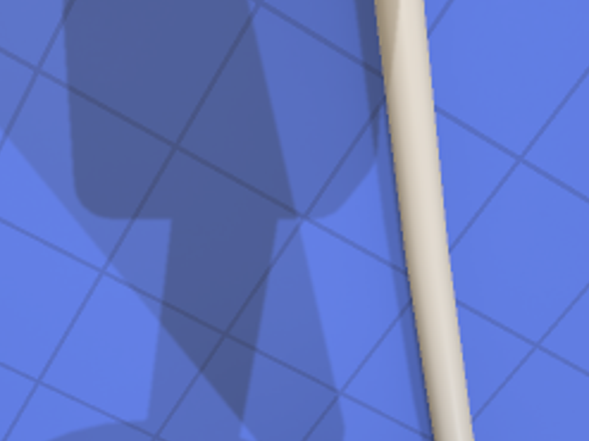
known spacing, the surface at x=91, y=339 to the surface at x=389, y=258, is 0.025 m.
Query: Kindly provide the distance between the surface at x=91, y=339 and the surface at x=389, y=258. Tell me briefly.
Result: 0.025 m
